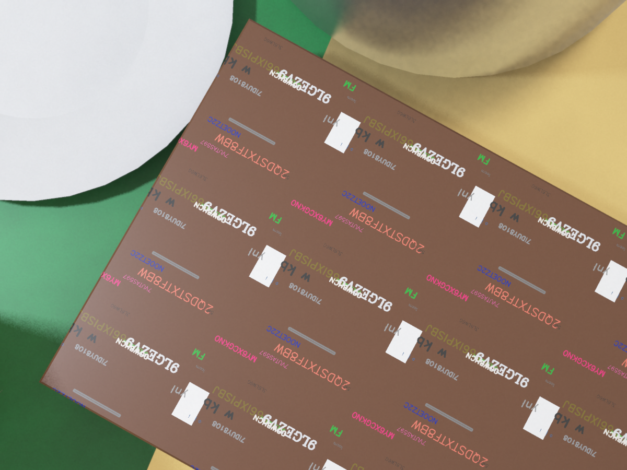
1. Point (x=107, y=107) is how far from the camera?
44.1 cm.
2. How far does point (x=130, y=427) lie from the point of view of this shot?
37.4 cm.
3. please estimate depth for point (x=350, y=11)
39.9 cm.
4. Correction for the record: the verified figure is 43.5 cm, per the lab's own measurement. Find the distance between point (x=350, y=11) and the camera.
43.5 cm.
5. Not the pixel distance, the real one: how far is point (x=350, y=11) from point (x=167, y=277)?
13.9 cm.
